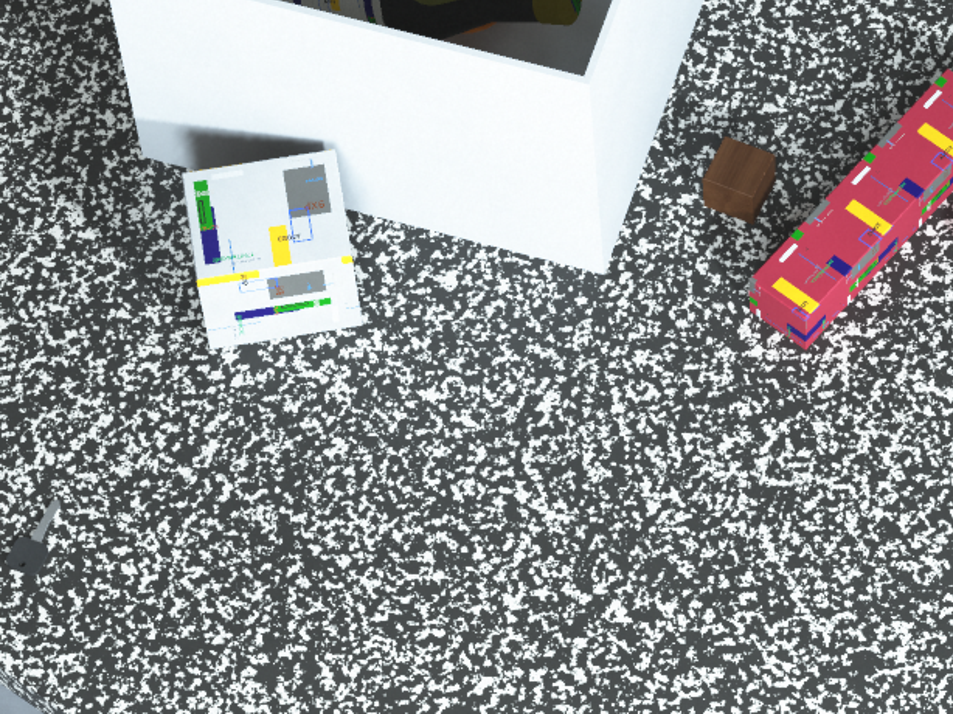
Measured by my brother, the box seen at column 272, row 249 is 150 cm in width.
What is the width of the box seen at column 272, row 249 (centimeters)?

150 cm can't be right. It looks like about 9 cm.

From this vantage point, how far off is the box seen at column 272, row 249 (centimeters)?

337 cm.

